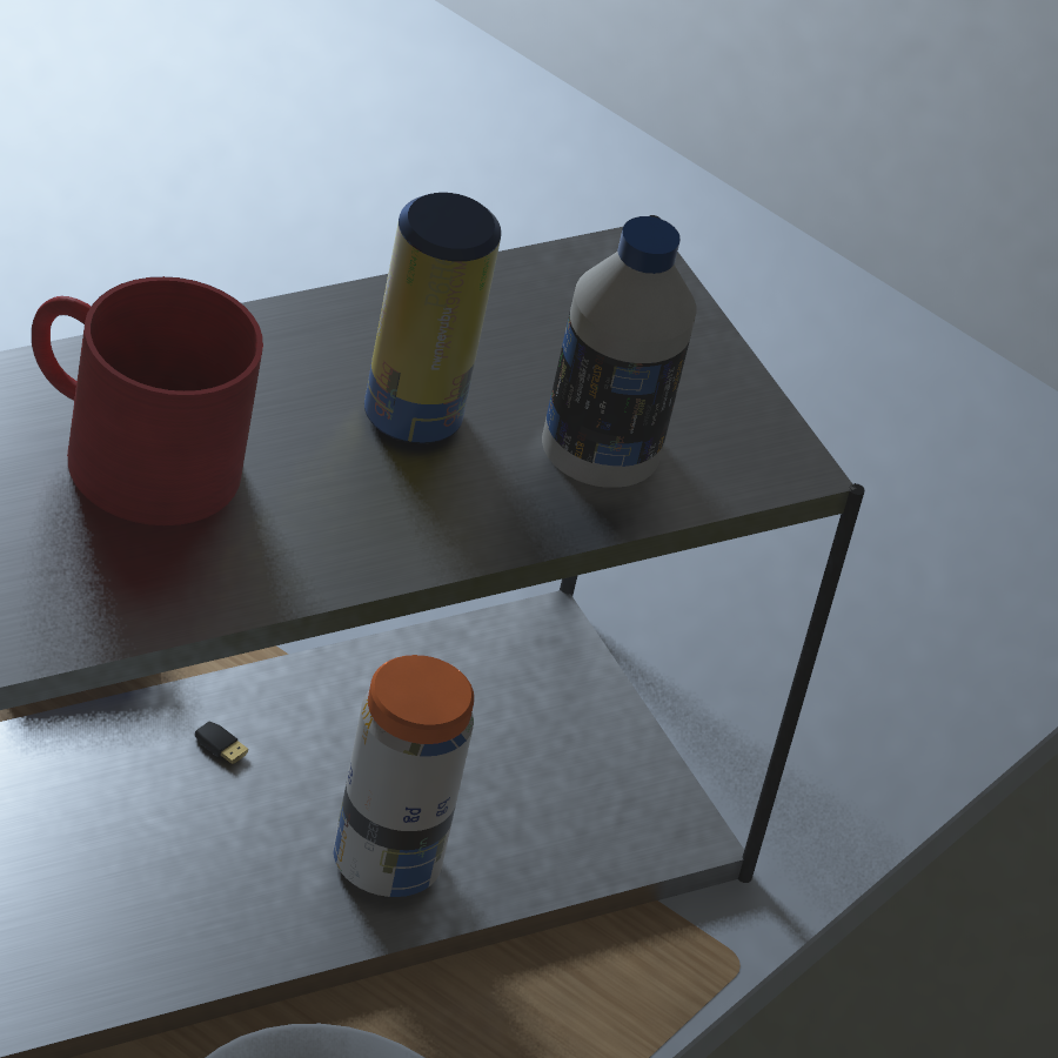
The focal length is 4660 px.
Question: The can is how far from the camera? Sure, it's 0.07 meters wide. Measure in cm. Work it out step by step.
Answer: Physical span = 7.0 cm (given)
Edge pixels: (383, 308), (481, 328)
Apparent span = √((481 - 383)² + (328 - 308)²) = 100 px
Depth = focal length × physical span / apparent span = 4660 × 7.0 / 100 = 326.2 cm
